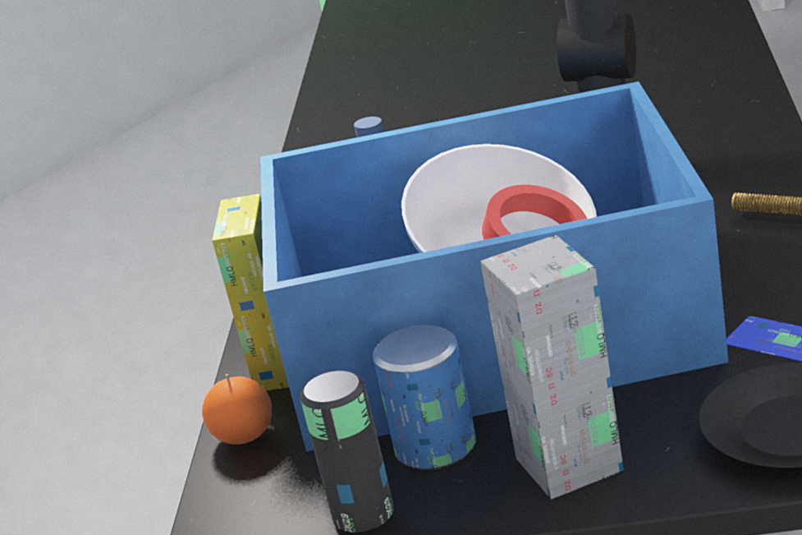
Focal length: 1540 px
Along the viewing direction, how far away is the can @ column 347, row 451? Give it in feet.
4.1 ft
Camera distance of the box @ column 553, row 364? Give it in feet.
4.1 ft
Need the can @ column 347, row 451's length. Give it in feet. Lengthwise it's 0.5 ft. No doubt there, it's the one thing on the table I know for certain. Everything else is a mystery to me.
0.5 ft
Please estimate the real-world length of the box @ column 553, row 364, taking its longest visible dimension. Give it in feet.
0.8 ft
